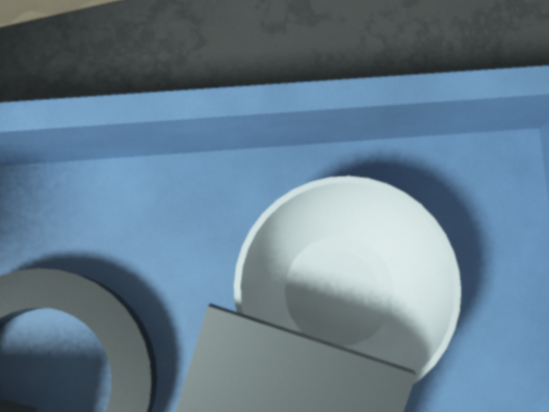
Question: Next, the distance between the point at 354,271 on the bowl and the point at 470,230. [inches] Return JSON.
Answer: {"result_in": 2.7}

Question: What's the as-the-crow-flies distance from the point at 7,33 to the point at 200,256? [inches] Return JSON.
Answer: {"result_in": 6.7}

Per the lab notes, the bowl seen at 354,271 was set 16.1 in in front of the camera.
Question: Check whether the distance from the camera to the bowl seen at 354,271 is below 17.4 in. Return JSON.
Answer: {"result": true}

